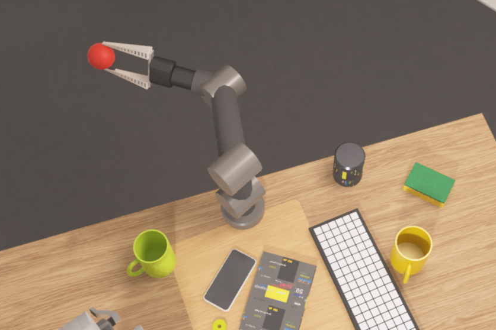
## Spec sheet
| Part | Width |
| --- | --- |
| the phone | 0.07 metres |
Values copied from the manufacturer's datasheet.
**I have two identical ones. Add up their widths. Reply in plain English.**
It works out to 0.14 metres.

